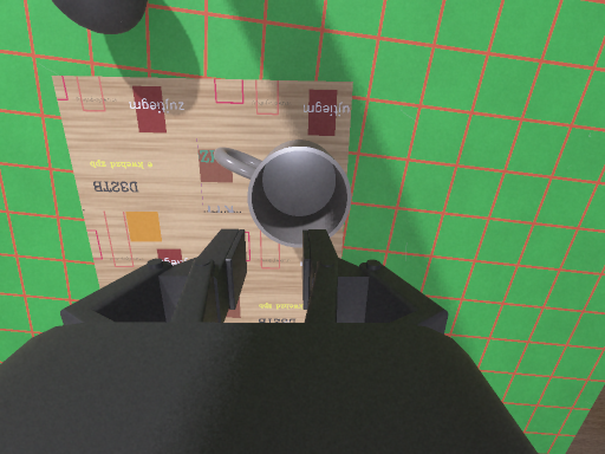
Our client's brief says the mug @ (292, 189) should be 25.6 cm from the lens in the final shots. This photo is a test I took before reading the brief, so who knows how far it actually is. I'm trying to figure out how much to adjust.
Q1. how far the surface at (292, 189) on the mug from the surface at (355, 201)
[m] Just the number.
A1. 0.065

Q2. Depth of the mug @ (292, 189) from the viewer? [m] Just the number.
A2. 0.298

